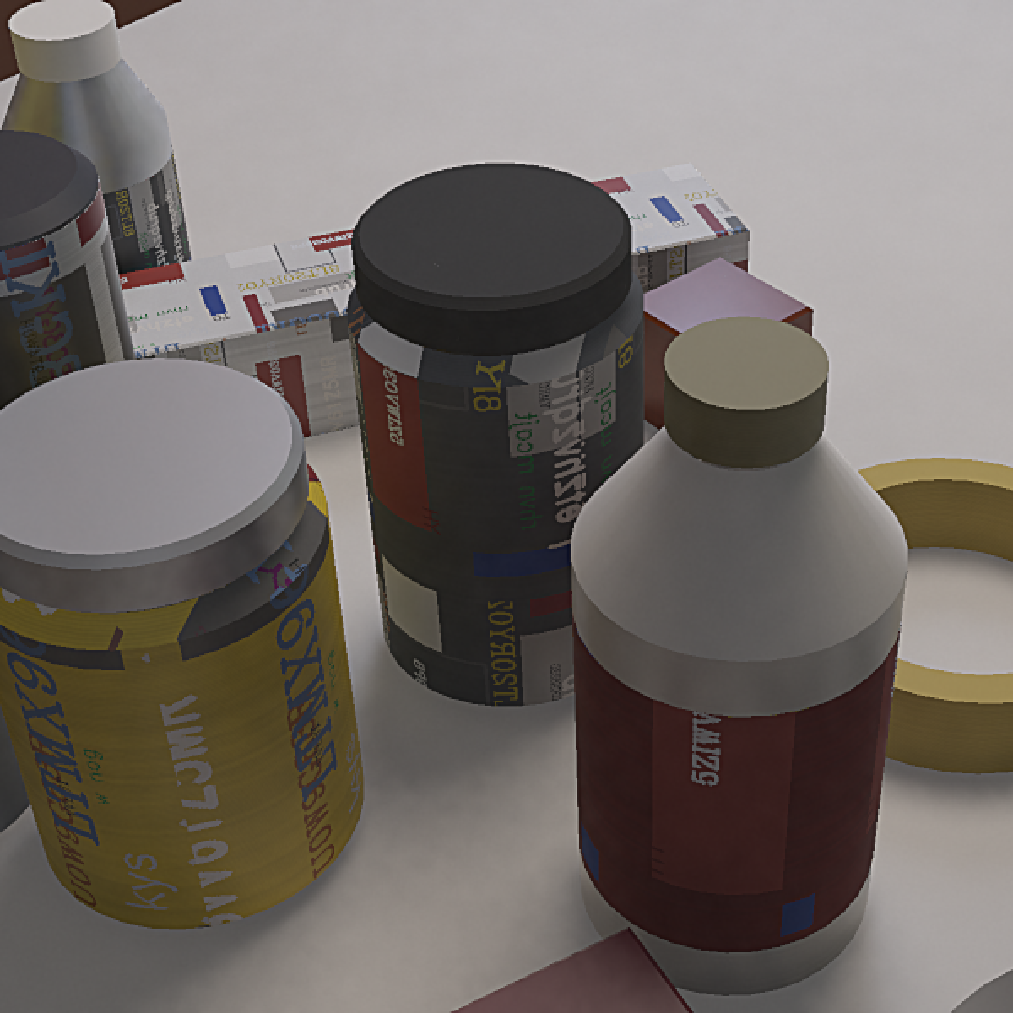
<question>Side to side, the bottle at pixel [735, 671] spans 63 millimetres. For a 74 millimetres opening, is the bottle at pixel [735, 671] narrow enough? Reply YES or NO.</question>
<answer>YES</answer>
